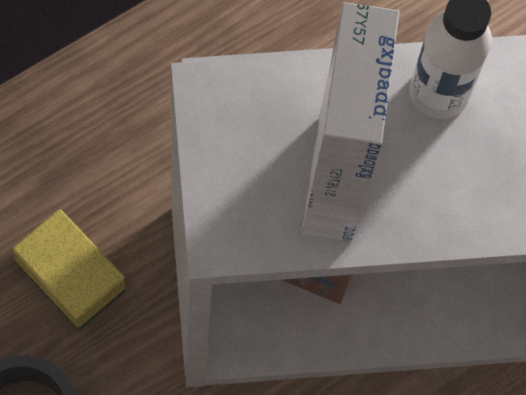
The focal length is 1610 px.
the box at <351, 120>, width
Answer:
3.9cm
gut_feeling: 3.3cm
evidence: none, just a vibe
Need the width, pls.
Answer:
3.9cm
